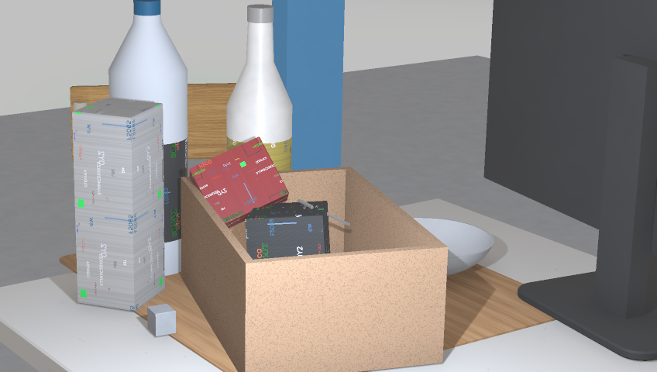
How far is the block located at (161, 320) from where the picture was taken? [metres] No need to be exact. 1.4
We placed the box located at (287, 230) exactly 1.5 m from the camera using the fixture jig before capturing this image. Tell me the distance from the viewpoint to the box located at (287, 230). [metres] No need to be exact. 1.5
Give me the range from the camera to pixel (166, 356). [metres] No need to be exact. 1.5
